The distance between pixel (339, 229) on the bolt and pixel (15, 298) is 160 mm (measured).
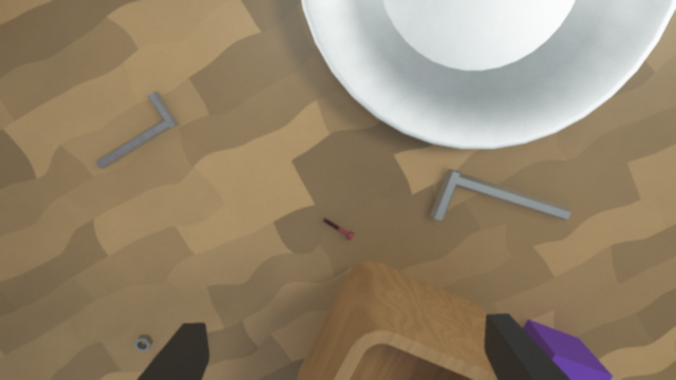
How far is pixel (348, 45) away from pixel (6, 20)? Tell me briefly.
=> Straight line: 140 mm.
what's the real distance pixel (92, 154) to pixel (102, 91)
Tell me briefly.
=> I get 28 mm.
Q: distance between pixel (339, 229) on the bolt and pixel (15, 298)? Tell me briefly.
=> I'll go with the given 160 mm.
